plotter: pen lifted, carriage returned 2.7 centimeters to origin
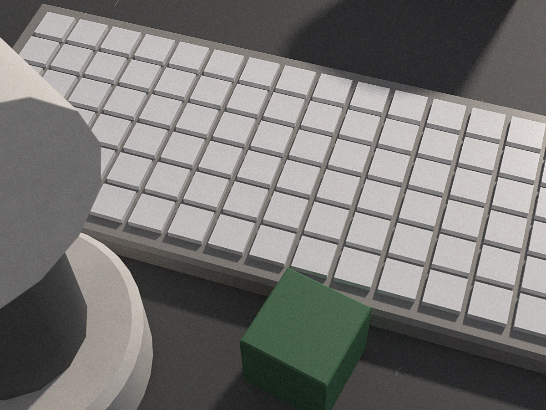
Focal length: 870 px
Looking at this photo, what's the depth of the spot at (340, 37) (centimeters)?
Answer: 47.5 centimeters, roughly.
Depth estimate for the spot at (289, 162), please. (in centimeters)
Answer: I'd estimate 40.5 centimeters.
